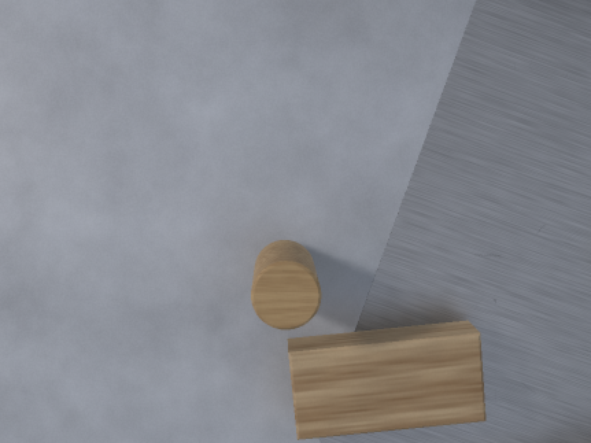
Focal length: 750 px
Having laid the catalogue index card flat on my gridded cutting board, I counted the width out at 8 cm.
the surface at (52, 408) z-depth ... 40.3 cm.
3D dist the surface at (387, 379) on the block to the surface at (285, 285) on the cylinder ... 8.3 cm.
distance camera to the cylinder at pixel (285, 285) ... 33.4 cm.
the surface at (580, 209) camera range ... 39.5 cm.
